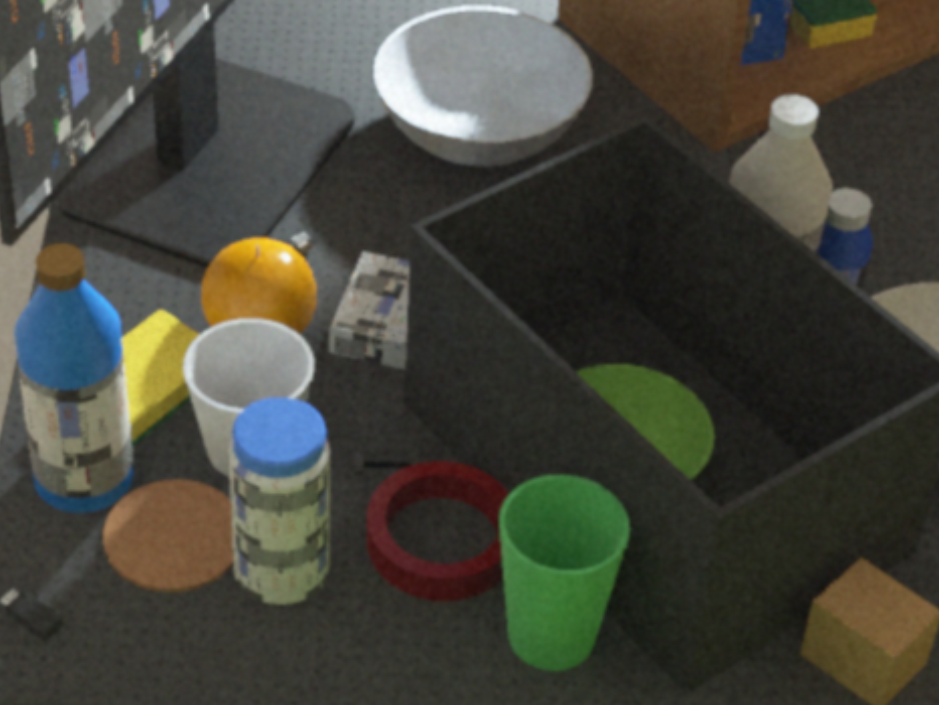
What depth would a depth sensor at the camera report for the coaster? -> 1.46 metres
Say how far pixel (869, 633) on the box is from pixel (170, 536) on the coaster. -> 0.45 metres
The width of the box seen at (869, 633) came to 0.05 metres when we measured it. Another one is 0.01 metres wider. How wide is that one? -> 0.06 metres
